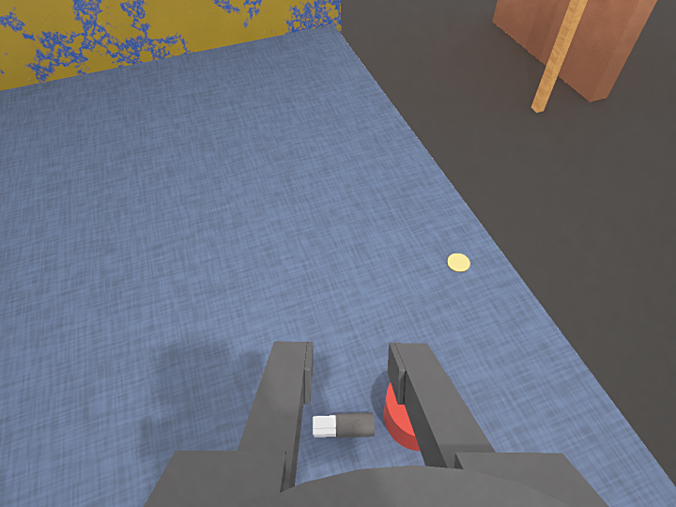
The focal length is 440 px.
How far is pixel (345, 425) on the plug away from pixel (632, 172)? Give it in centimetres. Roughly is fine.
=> The direct distance between pixel (345, 425) on the plug and pixel (632, 172) works out to 179 cm.
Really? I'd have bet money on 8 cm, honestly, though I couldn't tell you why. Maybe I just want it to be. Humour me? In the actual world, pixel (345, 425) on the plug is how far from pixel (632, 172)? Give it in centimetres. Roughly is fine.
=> Measured in 3D, the distance from pixel (345, 425) on the plug to pixel (632, 172) is 179 cm.
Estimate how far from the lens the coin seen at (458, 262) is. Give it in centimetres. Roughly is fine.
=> The distance between the lens and the coin seen at (458, 262) is 38 cm.
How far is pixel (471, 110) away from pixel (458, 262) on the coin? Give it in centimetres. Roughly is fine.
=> Taking depth into account, pixel (458, 262) on the coin and pixel (471, 110) are 171 cm apart.
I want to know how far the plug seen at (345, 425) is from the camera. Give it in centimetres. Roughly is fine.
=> Relative to the camera, the plug seen at (345, 425) sits at a depth of 29 cm.
